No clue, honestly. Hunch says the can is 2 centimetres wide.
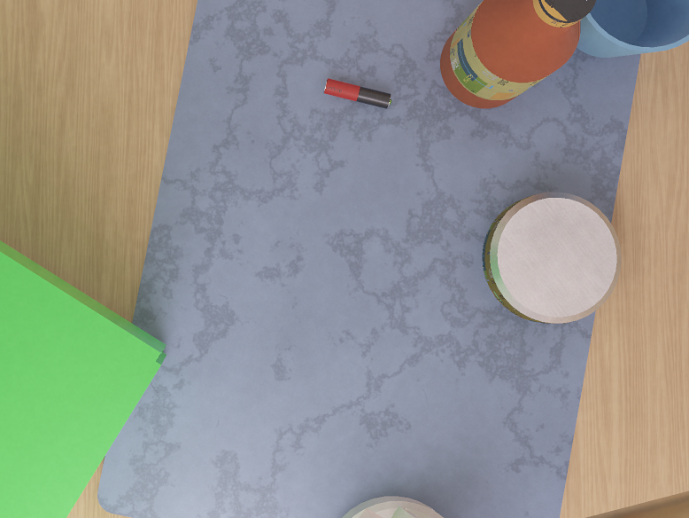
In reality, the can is 9 centimetres wide.
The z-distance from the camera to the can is 99 centimetres.
